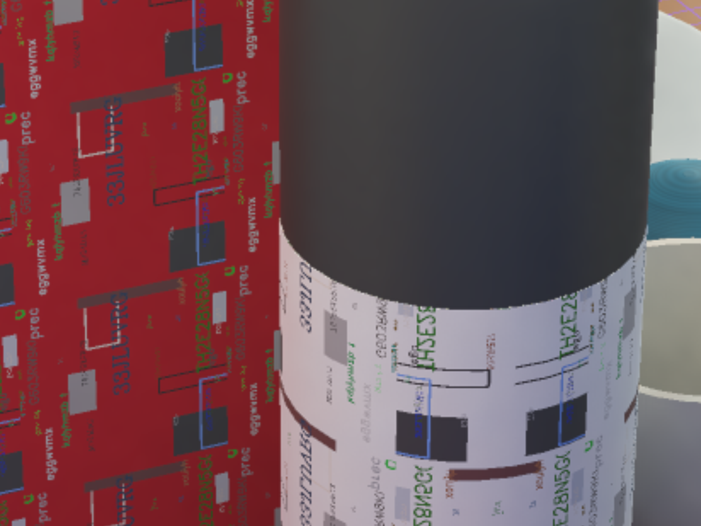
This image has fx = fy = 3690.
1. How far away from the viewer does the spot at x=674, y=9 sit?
51.8 in.
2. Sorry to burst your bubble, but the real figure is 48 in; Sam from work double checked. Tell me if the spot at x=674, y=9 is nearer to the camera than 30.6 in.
No.
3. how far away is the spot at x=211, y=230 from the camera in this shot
34.9 in.
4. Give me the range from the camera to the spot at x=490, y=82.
29.8 in.
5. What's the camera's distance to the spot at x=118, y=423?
35.6 in.
